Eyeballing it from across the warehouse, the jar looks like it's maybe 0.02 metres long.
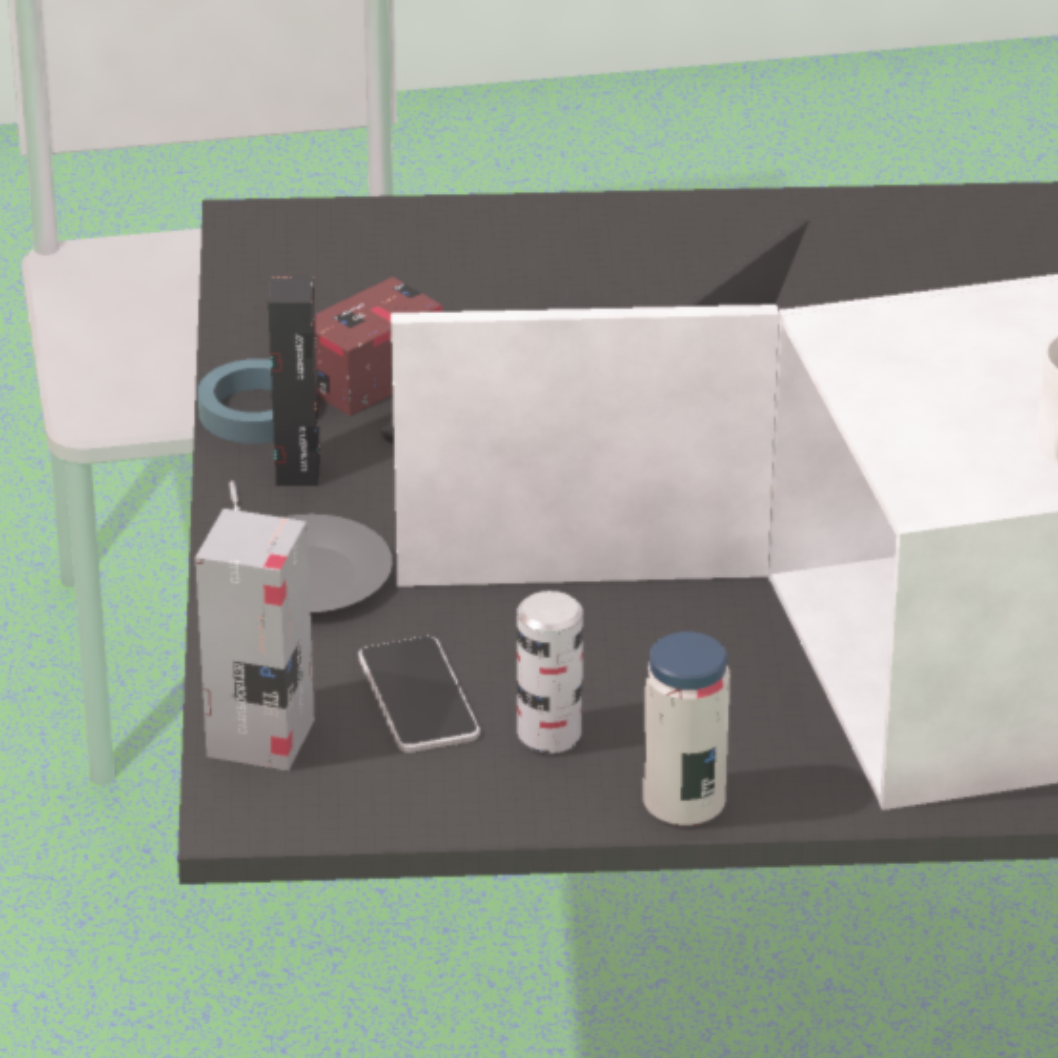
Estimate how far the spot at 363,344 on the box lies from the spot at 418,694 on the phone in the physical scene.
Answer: Roughly 0.46 metres in a straight line.
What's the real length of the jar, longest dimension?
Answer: About 0.16 metres.
